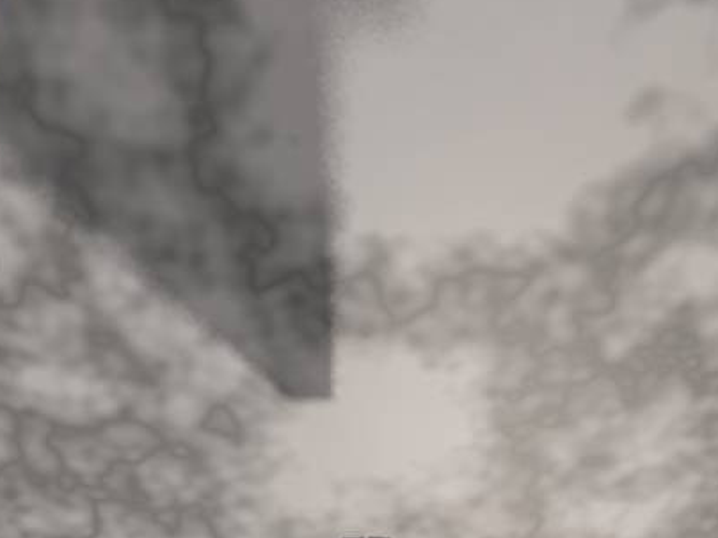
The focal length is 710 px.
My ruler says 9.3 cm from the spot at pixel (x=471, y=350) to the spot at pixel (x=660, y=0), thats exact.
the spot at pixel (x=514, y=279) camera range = 18.5 cm
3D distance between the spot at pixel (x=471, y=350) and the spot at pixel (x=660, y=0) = 9.3 cm
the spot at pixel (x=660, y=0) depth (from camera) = 15.6 cm
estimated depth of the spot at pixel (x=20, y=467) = 20.1 cm
